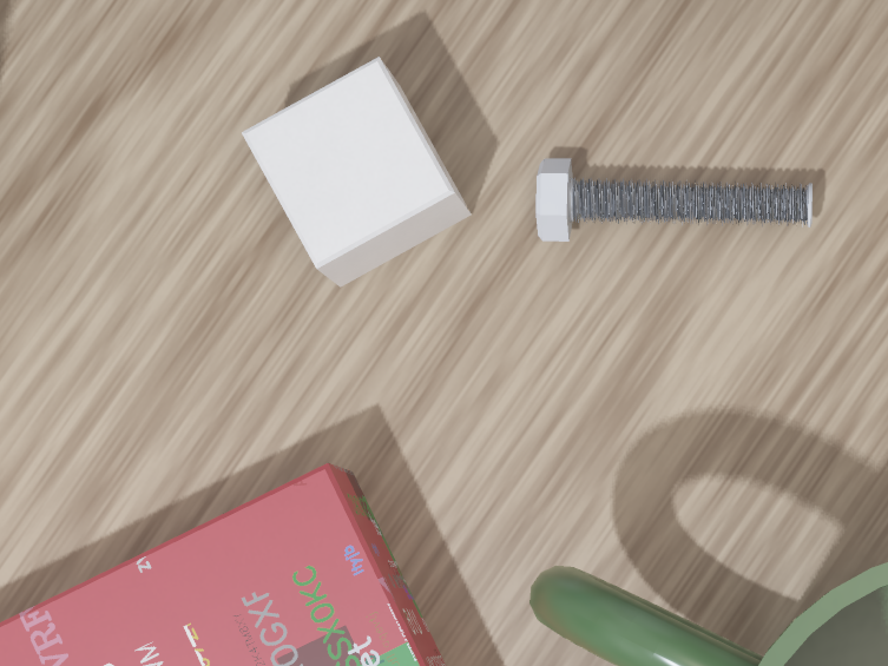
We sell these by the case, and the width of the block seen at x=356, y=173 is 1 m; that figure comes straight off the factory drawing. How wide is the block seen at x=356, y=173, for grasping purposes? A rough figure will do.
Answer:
I think there's been a mix-up: it looks like 1 inch, not 1 m.
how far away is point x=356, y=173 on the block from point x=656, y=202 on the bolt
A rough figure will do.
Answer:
2 inches
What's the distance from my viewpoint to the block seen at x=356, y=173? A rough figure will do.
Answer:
18 inches
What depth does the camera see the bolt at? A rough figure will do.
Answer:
19 inches
